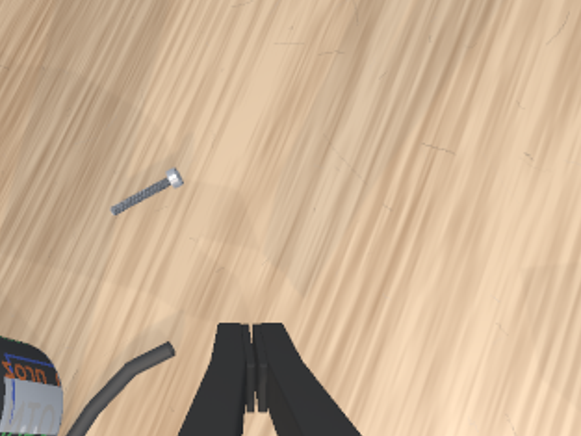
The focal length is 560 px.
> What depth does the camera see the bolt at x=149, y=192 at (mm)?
Roughly 213 millimetres from the viewpoint.
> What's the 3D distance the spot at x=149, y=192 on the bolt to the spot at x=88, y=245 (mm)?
About 34 millimetres apart.
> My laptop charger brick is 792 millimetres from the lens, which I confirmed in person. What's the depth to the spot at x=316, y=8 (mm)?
Roughly 233 millimetres.
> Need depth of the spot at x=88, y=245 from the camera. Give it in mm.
Looks like 216 millimetres.
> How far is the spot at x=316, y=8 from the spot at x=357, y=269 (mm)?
roughly 110 millimetres
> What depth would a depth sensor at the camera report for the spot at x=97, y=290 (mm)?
Roughly 208 millimetres.
